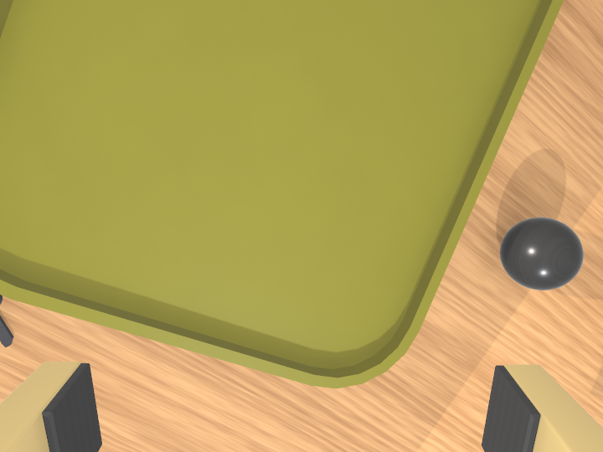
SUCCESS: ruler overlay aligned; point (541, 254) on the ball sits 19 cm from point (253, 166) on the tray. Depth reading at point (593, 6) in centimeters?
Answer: 29.9
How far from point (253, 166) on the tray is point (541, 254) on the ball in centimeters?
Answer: 19
